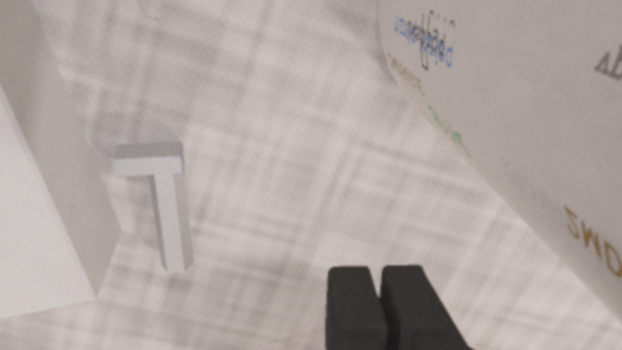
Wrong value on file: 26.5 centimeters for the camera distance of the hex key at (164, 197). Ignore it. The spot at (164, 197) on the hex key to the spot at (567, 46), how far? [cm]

9.4 centimeters

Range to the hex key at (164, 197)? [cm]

12.2 centimeters

